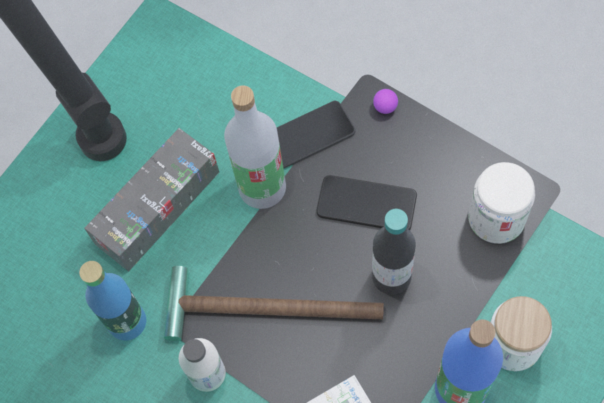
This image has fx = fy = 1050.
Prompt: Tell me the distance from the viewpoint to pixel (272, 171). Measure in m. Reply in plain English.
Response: In camera coordinates, pixel (272, 171) has a depth of 1.55 m.

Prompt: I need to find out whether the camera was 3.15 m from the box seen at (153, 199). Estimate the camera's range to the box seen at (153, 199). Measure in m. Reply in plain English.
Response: The distance from the camera to the box seen at (153, 199) is 1.6 m.

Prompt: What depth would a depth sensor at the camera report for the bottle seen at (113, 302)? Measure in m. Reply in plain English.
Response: The distance from the camera to the bottle seen at (113, 302) is 1.45 m.

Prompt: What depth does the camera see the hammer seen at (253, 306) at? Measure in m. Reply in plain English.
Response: Along the camera's viewing axis, the hammer seen at (253, 306) is 1.57 m out.

